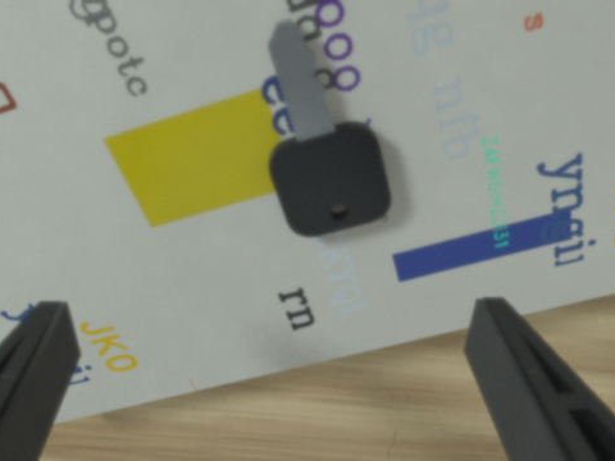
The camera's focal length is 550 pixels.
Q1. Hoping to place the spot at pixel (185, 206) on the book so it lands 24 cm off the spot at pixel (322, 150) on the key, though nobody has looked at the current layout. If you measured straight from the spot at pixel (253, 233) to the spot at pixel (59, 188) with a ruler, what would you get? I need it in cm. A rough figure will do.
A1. roughly 4 cm

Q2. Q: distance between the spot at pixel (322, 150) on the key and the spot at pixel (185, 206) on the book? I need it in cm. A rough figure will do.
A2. roughly 3 cm

